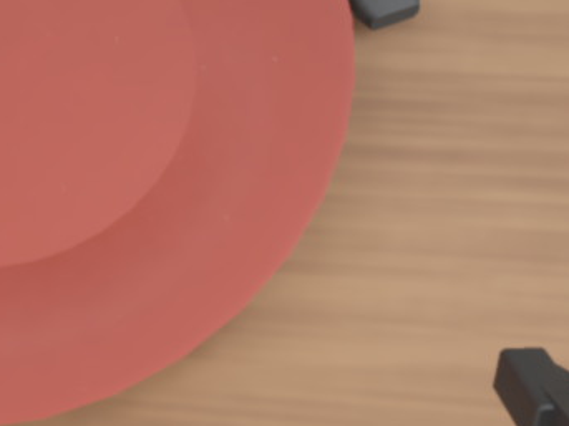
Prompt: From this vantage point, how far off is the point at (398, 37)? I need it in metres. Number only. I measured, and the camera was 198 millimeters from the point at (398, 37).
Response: 0.198

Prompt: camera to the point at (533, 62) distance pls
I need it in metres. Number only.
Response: 0.197

